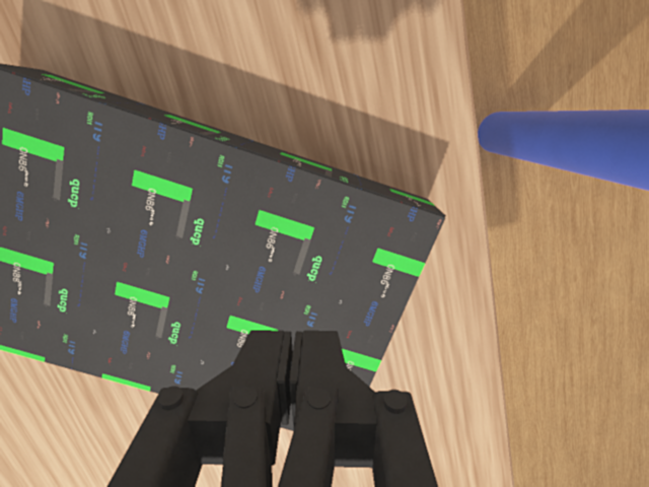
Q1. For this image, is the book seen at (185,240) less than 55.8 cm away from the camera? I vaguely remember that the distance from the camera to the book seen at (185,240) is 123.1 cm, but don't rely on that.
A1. yes

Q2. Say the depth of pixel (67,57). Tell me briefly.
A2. Pixel (67,57) sits 18 cm from the camera.

